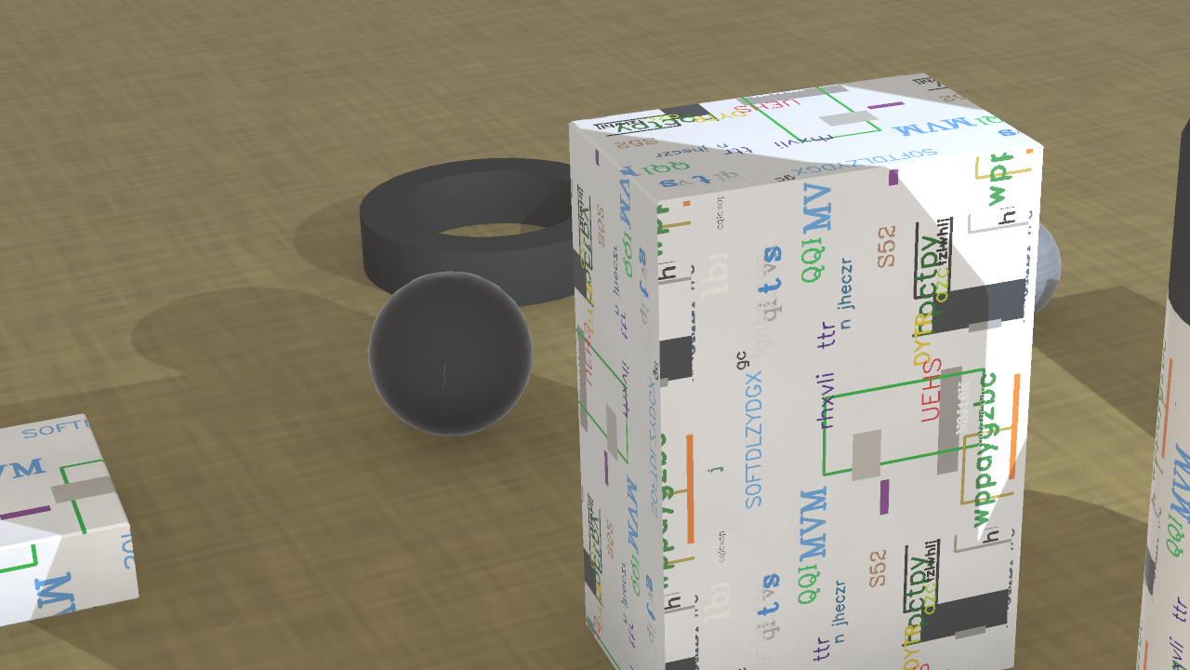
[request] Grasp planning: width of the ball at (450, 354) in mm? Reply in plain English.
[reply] roughly 55 mm
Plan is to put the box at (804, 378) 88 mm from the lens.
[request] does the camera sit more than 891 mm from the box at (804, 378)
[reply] No
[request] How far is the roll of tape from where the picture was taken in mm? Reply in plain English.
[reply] It's roughly 953 mm from the lens.
